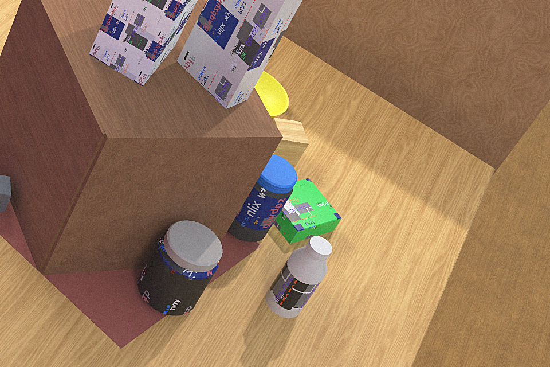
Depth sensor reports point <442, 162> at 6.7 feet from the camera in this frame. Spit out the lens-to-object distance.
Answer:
In camera coordinates, point <442, 162> has a depth of 6.7 feet.
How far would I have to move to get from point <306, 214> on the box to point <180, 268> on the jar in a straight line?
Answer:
A straight line from point <306, 214> on the box to point <180, 268> on the jar would be 1 foot long.
